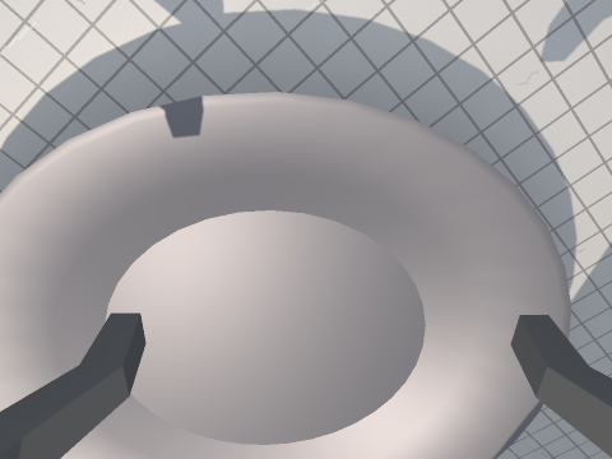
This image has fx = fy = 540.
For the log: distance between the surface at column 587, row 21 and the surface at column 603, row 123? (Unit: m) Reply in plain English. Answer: In the real scene, the surface at column 587, row 21 and the surface at column 603, row 123 are separated by 0.034 m, point to point.
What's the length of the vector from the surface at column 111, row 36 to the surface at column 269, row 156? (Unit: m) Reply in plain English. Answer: The distance from the surface at column 111, row 36 to the surface at column 269, row 156 is 0.055 m.
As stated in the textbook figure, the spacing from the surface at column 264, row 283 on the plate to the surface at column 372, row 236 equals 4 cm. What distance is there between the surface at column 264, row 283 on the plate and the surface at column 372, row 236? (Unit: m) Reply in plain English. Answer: In the real scene, the surface at column 264, row 283 on the plate and the surface at column 372, row 236 are separated by 0.04 m, point to point.
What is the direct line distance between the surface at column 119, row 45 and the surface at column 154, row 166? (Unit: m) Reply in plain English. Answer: In the real scene, the surface at column 119, row 45 and the surface at column 154, row 166 are separated by 0.033 m, point to point.
